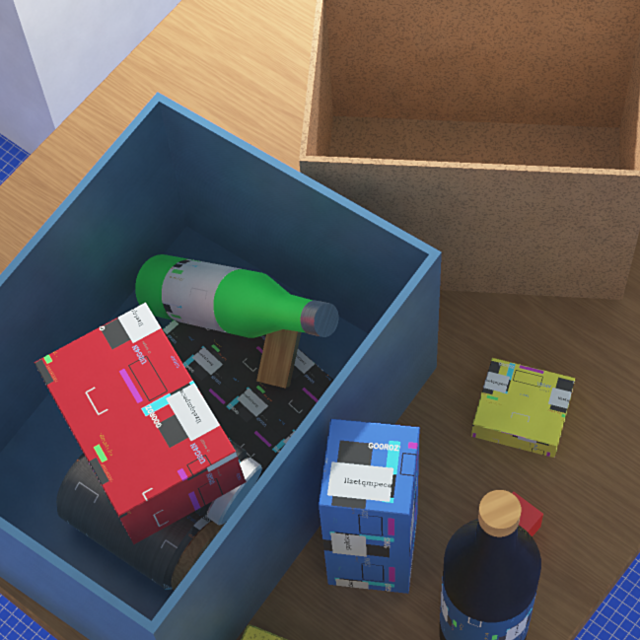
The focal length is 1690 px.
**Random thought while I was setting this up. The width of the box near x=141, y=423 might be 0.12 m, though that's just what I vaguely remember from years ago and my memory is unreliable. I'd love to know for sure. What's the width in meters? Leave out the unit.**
0.11

